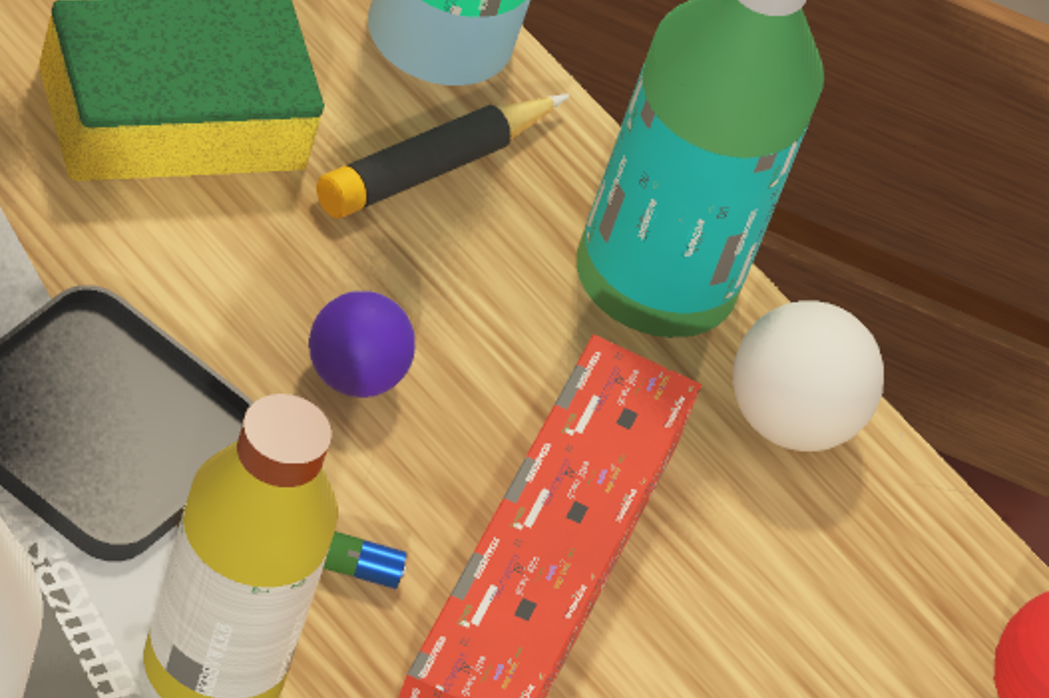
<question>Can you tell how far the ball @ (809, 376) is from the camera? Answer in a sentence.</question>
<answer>The camera is 1.9 m from the ball @ (809, 376).</answer>
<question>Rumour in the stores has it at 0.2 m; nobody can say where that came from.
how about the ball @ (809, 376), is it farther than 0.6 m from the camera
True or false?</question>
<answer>true</answer>
